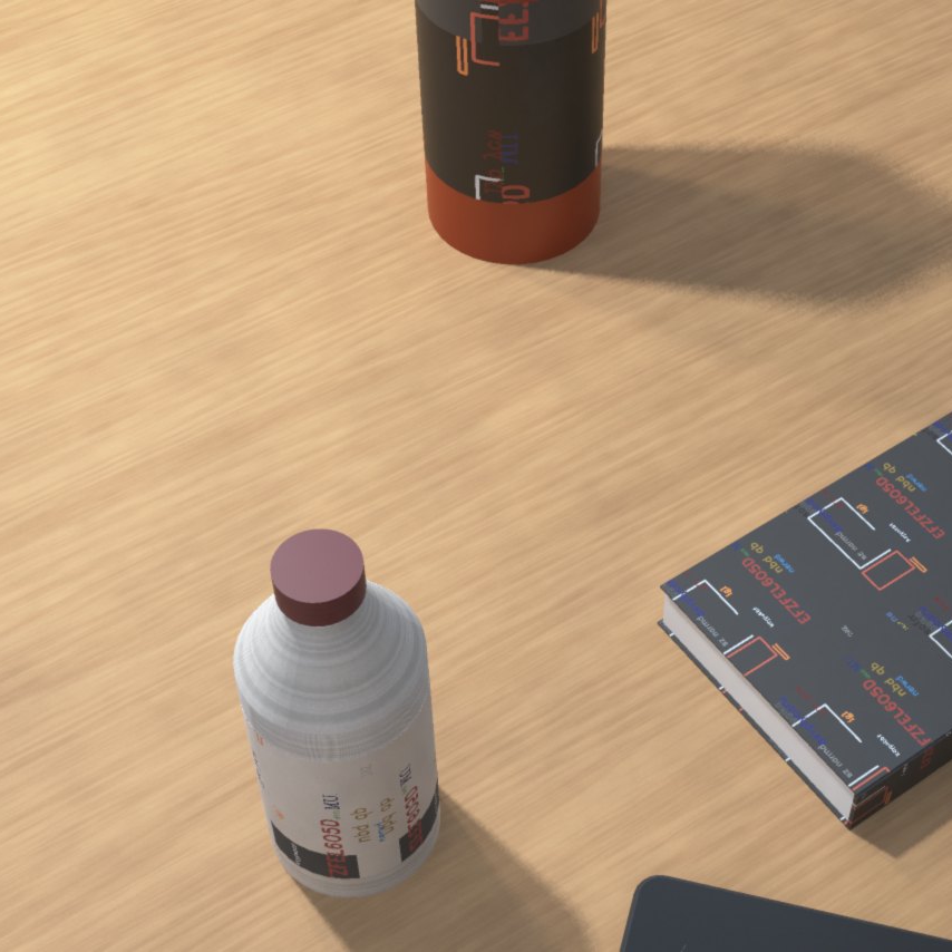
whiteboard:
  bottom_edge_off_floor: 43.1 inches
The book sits 30.2 inches from the camera.
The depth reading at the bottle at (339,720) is 24.5 inches.
